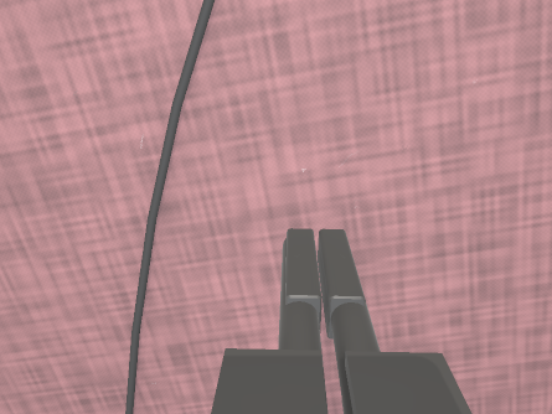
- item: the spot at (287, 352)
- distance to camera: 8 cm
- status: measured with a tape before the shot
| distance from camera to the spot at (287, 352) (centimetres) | 8 |
